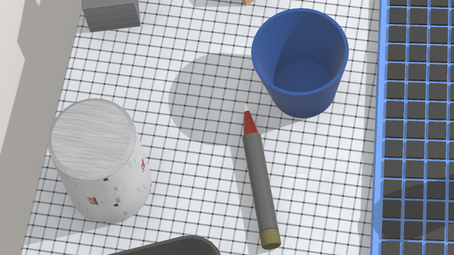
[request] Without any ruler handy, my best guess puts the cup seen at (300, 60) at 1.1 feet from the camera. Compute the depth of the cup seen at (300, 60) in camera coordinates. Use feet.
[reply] about 4.7 feet
